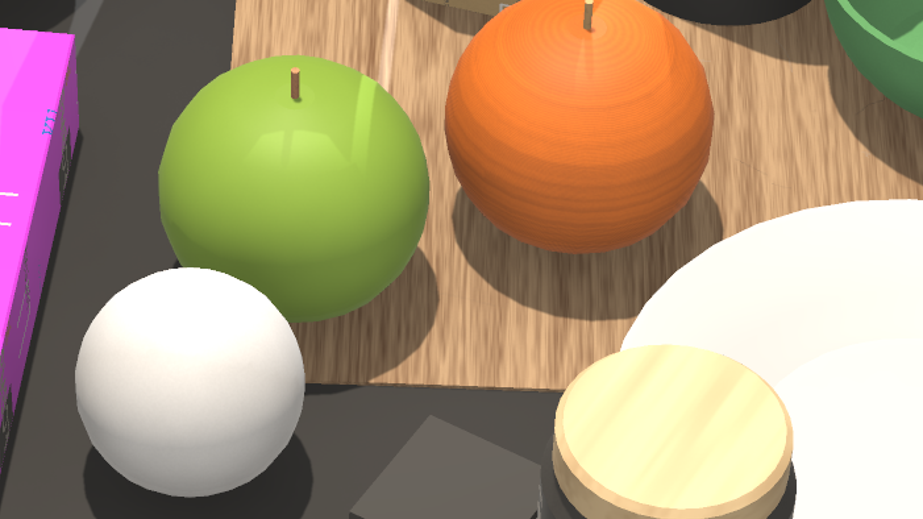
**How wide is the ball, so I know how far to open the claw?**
0.065 meters

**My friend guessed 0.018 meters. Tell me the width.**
0.065 meters

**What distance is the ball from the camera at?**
1.076 meters

